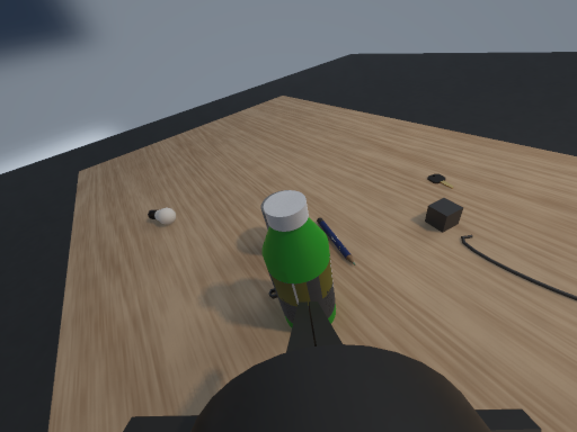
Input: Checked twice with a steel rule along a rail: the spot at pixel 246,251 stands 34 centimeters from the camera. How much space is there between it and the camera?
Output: 34 centimeters
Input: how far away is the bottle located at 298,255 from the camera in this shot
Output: 17.6 centimeters
